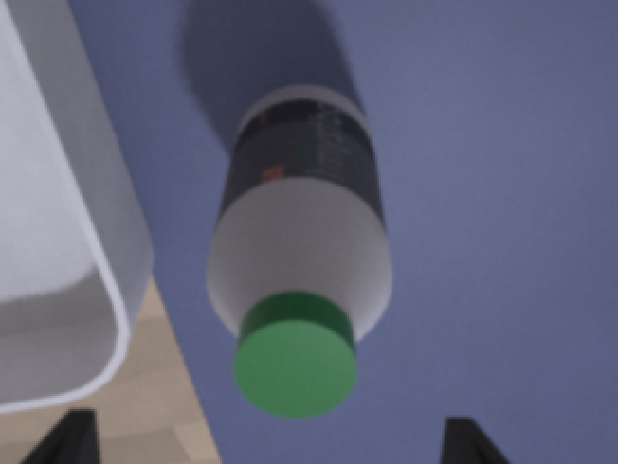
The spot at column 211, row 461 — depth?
About 15.5 in.
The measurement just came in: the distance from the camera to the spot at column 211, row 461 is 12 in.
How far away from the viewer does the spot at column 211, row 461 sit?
12 in.
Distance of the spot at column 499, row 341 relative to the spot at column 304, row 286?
About 5.4 in.
